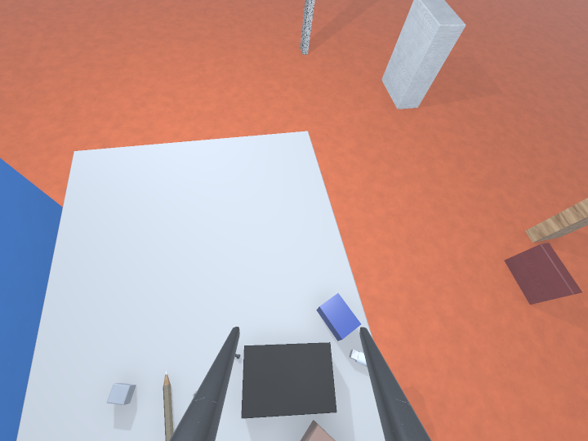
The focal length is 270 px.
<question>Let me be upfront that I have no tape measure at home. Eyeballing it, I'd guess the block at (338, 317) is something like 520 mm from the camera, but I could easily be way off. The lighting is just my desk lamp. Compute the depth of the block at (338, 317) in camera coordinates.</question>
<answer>~441 mm.</answer>
